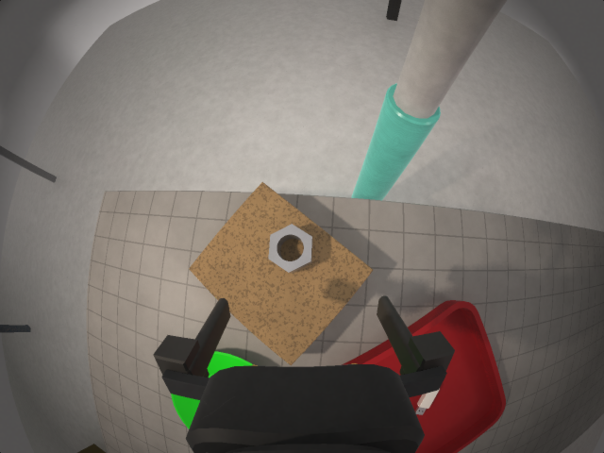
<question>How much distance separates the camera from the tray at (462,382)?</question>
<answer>0.21 meters</answer>
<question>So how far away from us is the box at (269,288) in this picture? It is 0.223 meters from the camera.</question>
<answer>0.223 meters</answer>
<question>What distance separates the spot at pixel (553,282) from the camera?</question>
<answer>0.224 meters</answer>
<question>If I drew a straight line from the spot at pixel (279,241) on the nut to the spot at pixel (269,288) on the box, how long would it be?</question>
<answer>0.049 meters</answer>
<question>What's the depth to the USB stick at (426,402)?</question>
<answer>0.203 meters</answer>
